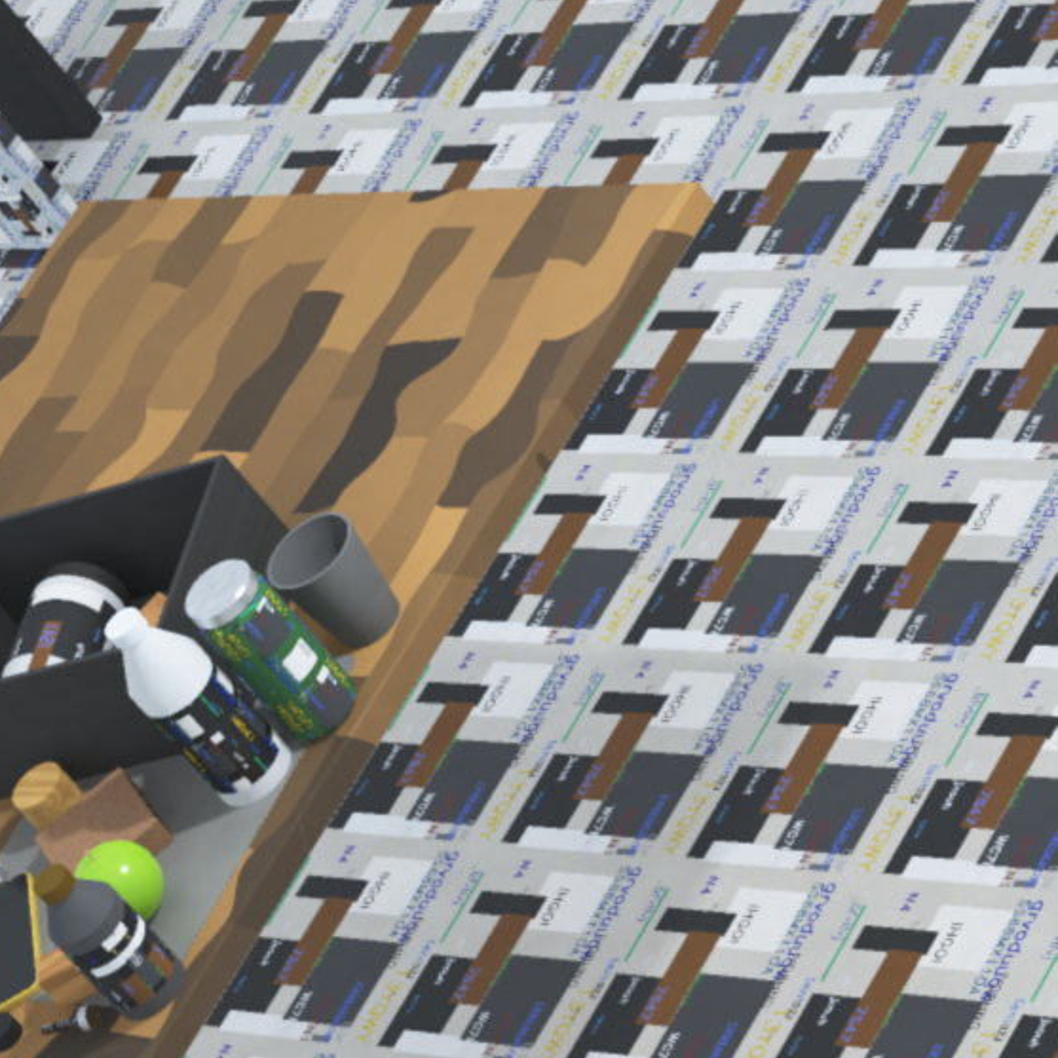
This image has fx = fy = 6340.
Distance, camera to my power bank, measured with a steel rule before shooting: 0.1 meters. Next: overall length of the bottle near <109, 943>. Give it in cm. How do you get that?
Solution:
Distance from the camera ≈ 476.4 cm
Endpoints: (42, 871), (166, 1004)
Apparent size = √((166 - 42)² + (1004 - 871)²) = 182 px
Actual size = distance from the camera × apparent size / focal length = 476.4 × 182 / 6340 = 13.7 cm
